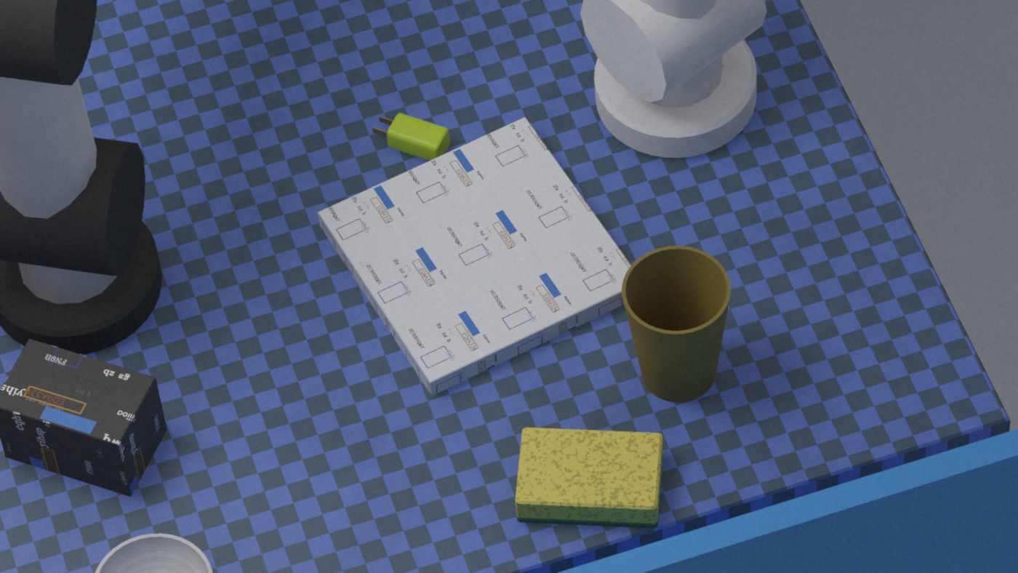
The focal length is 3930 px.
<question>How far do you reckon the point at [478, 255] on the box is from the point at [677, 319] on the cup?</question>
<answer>0.18 meters</answer>
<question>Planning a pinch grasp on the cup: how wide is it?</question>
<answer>0.08 meters</answer>
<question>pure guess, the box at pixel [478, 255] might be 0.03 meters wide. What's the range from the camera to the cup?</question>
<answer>3.14 meters</answer>
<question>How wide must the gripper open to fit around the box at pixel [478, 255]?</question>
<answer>0.2 meters</answer>
